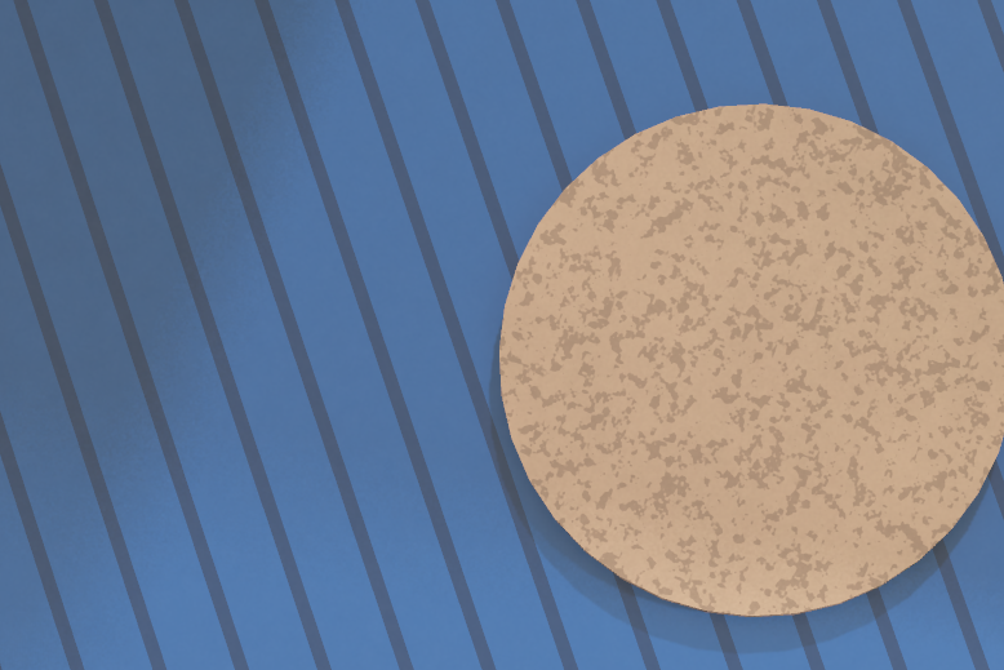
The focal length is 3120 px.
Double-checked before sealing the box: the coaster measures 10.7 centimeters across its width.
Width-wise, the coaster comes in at 10.7 centimeters.
